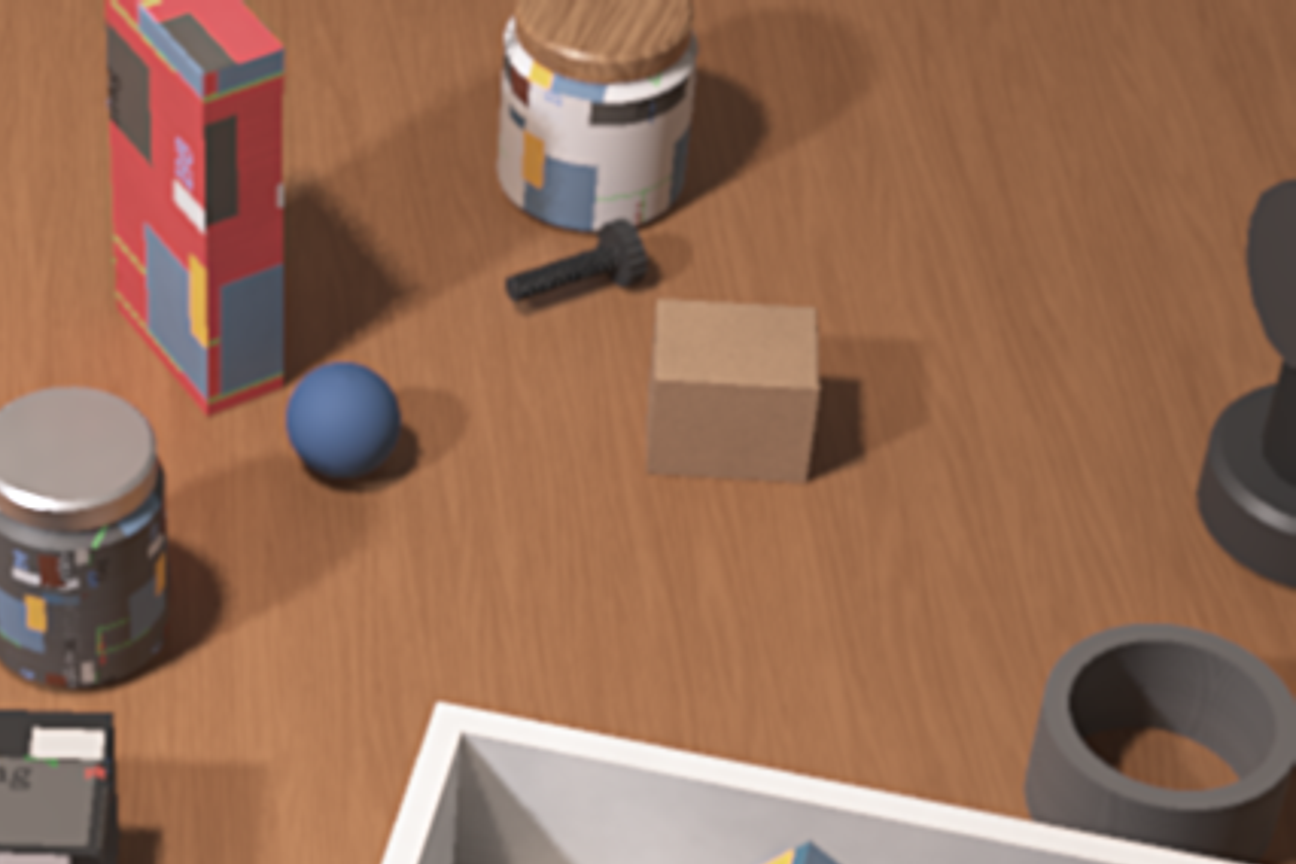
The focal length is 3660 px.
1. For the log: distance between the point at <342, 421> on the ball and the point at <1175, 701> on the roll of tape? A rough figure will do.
1 ft
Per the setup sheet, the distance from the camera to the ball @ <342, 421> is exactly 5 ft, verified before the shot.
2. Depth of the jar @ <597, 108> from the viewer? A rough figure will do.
5 ft
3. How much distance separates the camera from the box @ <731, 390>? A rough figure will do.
5 ft
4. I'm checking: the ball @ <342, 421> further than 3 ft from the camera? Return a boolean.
true
